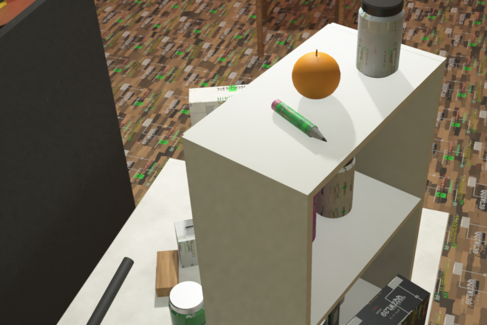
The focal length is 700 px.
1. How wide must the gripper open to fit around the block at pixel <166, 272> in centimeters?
4.5
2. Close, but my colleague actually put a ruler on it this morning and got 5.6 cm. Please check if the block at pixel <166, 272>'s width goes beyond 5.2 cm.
yes
